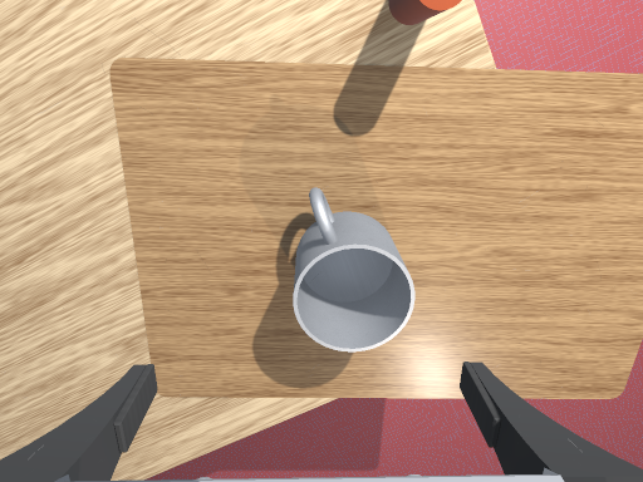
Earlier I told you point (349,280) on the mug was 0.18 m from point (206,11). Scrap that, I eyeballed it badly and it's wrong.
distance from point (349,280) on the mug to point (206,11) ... 0.246 m
